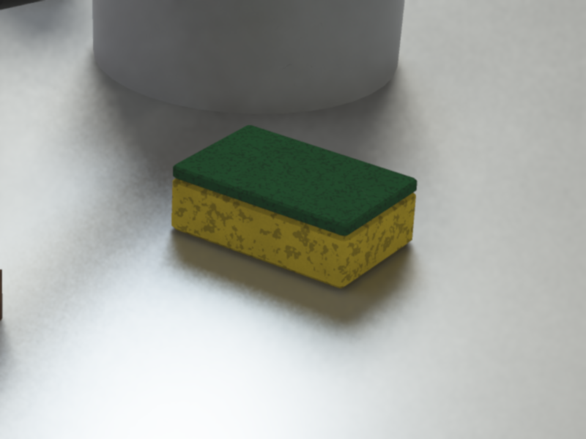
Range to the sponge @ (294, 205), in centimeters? Somewhere near 92.5 cm.
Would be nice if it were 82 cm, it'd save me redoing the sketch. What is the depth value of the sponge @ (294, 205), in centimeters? 92.5 cm or so.
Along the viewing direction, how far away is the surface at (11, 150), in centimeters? That's 103.5 cm.
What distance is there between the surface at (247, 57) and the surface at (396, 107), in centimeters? It's about 8.6 cm.
